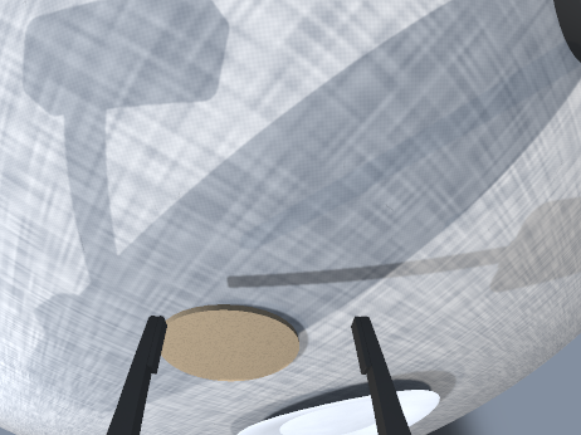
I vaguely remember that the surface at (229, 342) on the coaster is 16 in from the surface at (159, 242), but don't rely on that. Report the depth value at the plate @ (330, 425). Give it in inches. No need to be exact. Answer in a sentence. The plate @ (330, 425) sits 12 in from the camera.
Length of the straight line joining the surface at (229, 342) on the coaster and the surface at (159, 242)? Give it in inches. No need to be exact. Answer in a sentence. The distance from the surface at (229, 342) on the coaster to the surface at (159, 242) is 3 in.
